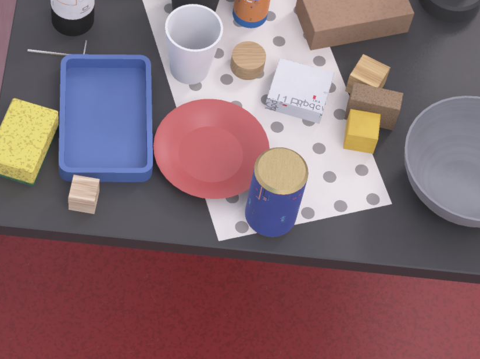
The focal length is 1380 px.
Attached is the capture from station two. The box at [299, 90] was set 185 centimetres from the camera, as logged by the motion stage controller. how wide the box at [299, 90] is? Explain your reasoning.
Depth ≈ 185.0 cm (your figure)
Endpoints: (272, 83), (326, 98)
Apparent span = √((326 - 272)² + (98 - 83)²) = 56 px
True span = depth · apparent span / focal length = 185.0 · 56 / 1380 = 7.5 cm
